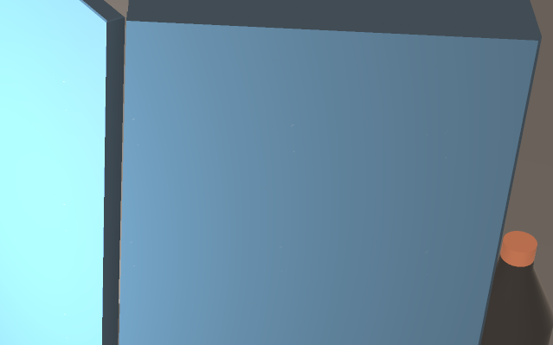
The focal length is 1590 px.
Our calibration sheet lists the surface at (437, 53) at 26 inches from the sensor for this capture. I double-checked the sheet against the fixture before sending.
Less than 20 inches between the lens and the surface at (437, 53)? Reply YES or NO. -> NO
